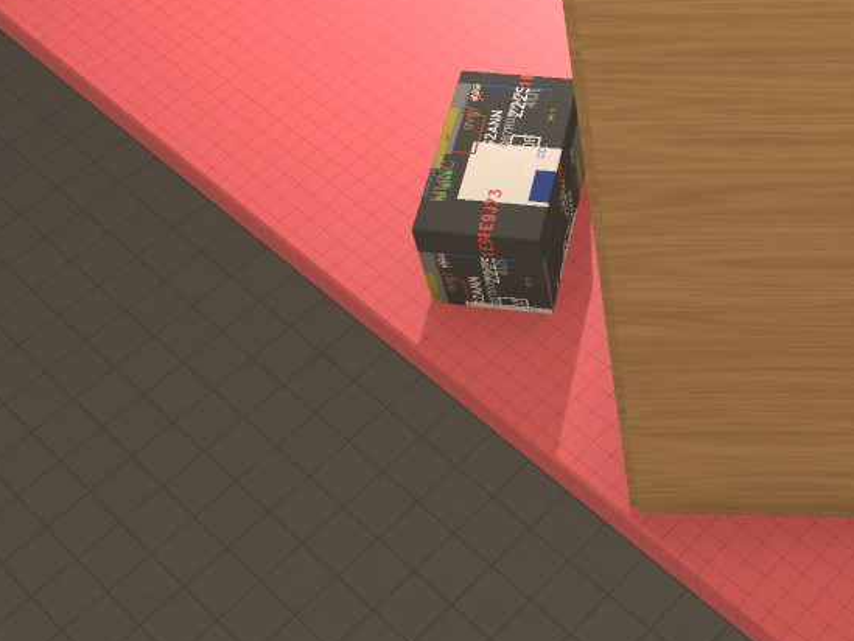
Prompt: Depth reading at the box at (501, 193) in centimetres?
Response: 82.2 centimeters

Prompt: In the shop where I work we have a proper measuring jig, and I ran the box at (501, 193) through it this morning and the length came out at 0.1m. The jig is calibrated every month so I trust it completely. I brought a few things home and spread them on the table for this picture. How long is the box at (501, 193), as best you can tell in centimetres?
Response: 10 centimeters

